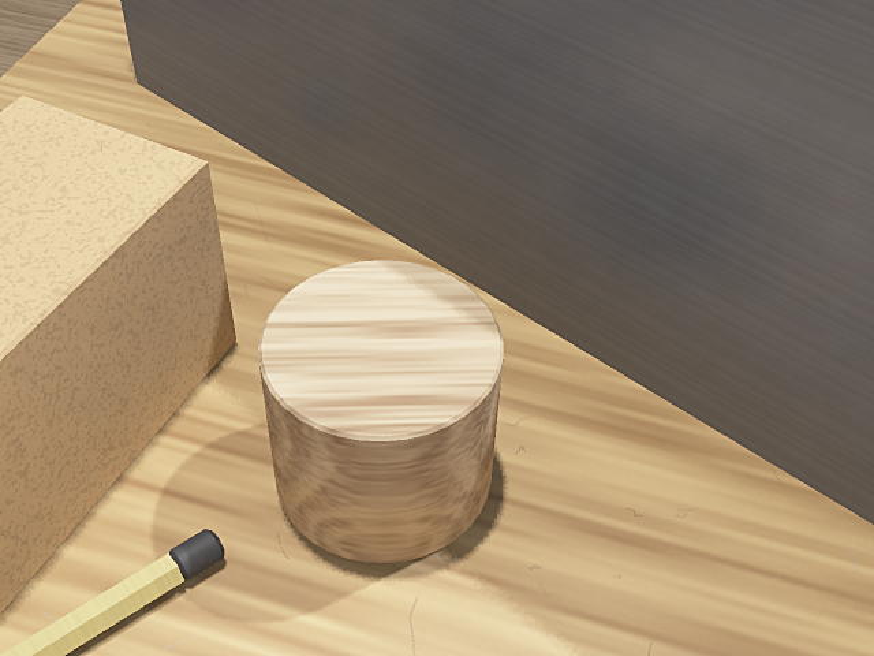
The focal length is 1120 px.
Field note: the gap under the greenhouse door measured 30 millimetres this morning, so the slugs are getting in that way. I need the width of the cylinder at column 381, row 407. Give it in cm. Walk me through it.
Distance ≈ 22.3 cm
Opposite edges: (265, 411), (497, 411)
Apparent span = 497 − 265 = 232 px
Physical span = distance × apparent span ÷ focal length = 22.3 × 232 ÷ 1120 = 4.6 cm
